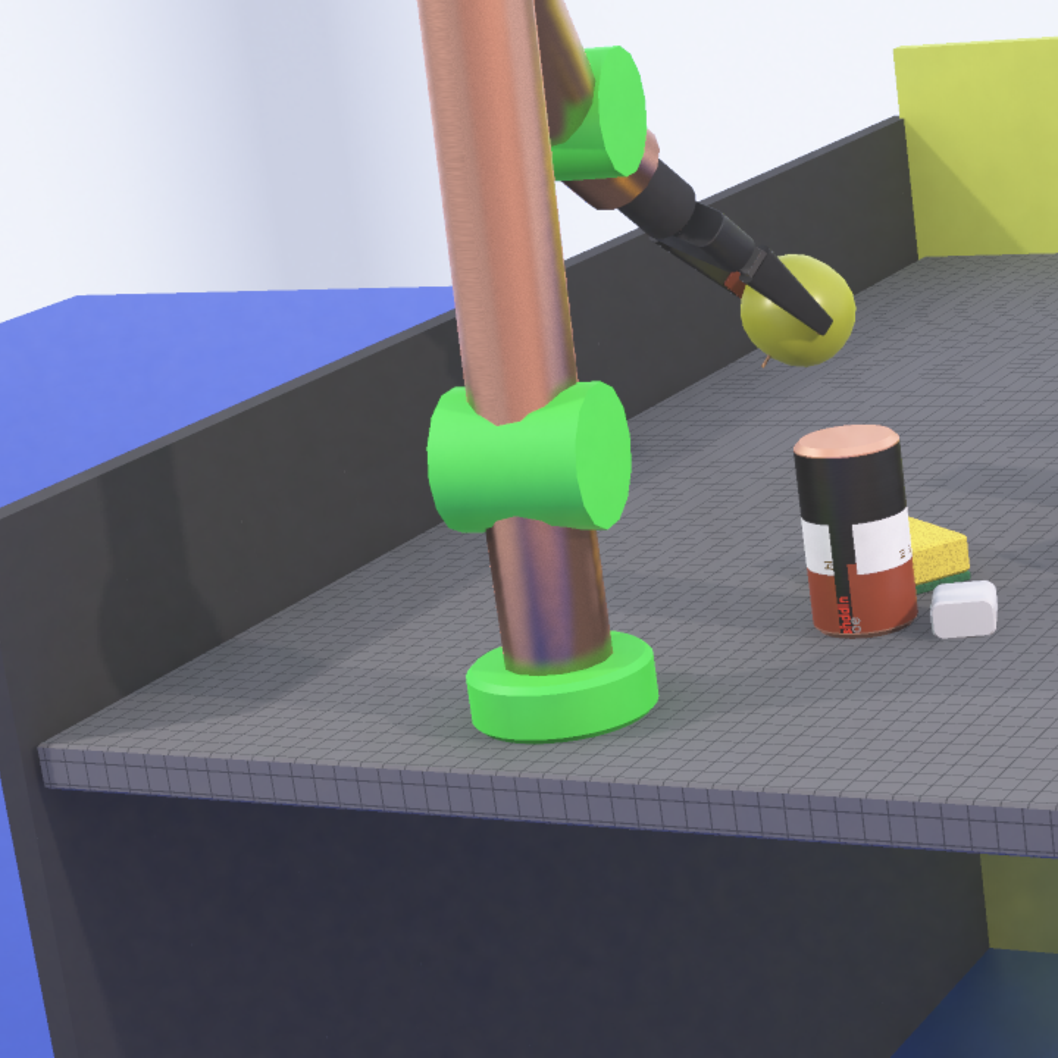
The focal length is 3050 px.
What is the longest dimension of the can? It measures roughly 0.4 feet.
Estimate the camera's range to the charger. Close to 6.1 feet.
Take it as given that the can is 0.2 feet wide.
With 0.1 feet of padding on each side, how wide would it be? Going by the figure you gave, it's 0.4 feet.
